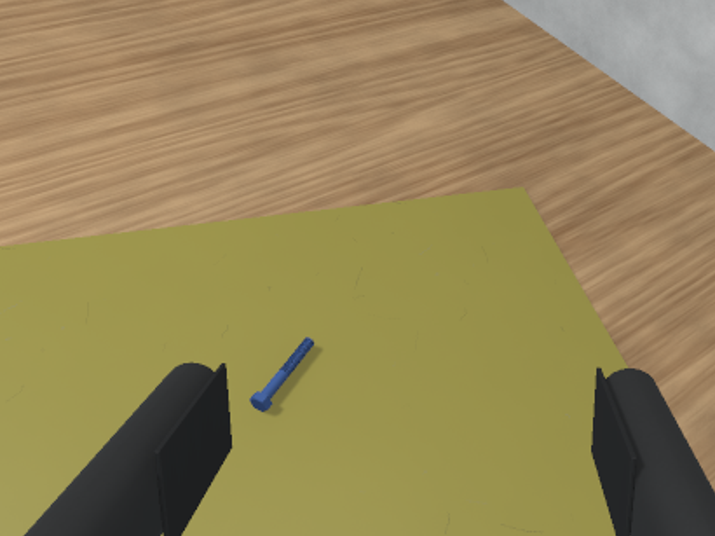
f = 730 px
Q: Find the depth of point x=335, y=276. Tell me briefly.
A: In camera coordinates, point x=335, y=276 has a depth of 0.359 m.
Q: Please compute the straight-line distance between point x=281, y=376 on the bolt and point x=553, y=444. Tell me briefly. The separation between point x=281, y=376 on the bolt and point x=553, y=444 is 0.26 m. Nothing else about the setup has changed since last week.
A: Between point x=281, y=376 on the bolt and point x=553, y=444, the distance is 0.26 m.
